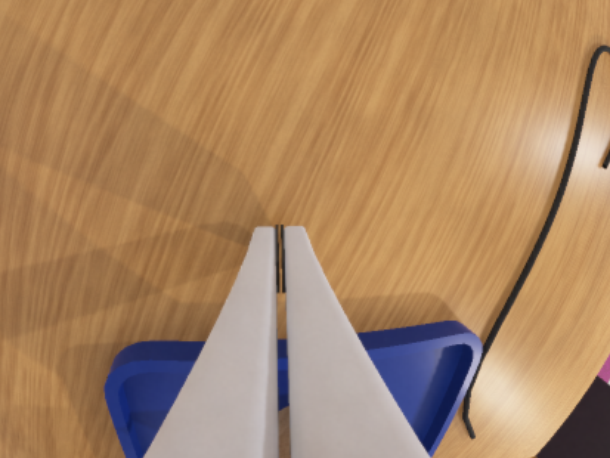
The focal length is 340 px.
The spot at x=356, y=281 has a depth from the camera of 0.125 m.
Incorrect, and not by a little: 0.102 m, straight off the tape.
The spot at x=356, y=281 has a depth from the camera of 0.102 m.
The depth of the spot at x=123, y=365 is 0.08 m.
